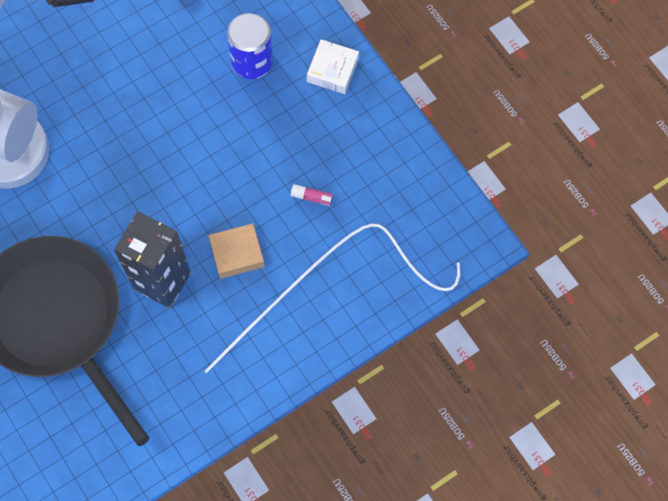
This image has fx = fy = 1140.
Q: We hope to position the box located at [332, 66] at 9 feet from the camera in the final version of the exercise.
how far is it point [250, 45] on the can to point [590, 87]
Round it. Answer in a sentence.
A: The distance from point [250, 45] on the can to point [590, 87] is 4 feet.
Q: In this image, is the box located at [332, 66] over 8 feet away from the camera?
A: No
